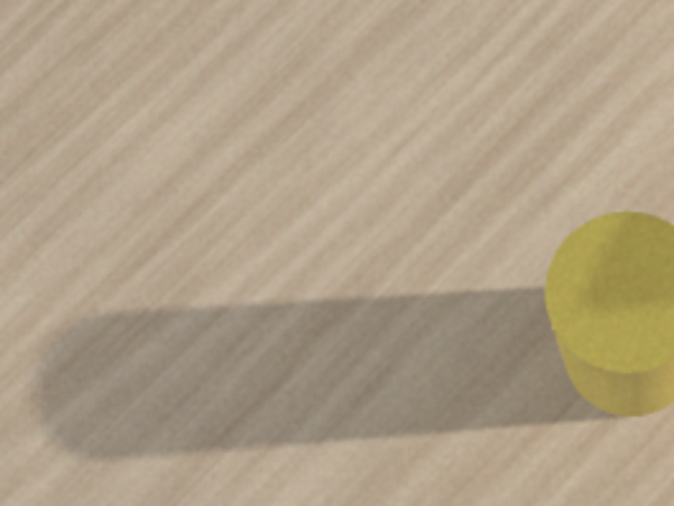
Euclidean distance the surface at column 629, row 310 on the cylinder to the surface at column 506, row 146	6.2 centimeters
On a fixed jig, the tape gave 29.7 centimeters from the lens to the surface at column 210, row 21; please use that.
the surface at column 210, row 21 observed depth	29.7 centimeters
